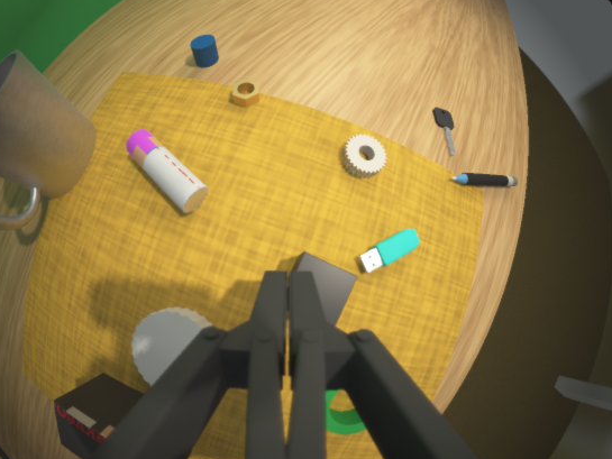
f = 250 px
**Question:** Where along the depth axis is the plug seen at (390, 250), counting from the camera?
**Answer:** That's 15 cm.

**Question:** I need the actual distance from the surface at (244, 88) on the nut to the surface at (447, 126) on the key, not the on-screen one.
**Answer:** My estimate is 17.9 cm.

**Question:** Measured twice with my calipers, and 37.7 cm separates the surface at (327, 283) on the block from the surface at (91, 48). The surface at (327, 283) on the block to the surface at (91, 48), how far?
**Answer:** Straight line: 37.7 cm.

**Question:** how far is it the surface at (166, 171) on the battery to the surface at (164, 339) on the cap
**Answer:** It comes to 10 cm.

